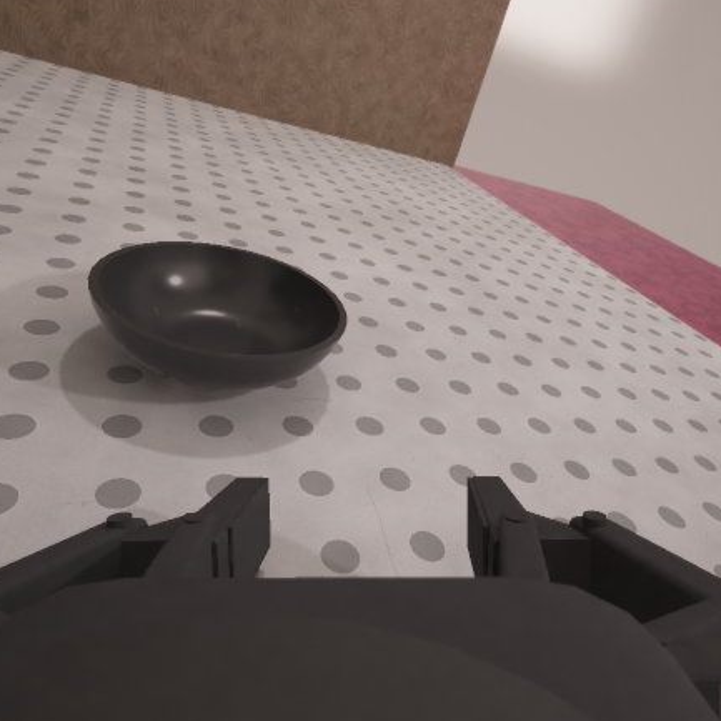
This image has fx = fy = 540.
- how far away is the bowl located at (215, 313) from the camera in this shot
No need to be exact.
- 24 centimetres
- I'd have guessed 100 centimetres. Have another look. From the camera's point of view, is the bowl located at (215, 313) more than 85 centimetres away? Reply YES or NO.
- NO
